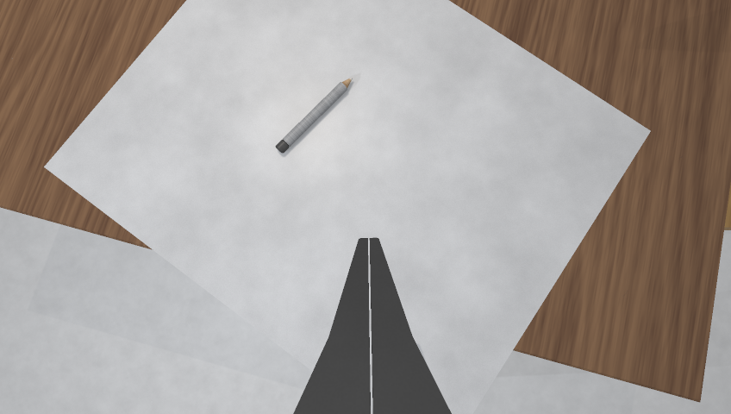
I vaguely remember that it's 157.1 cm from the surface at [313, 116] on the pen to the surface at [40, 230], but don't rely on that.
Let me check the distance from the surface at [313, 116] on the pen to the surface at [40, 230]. About 147.5 cm apart.
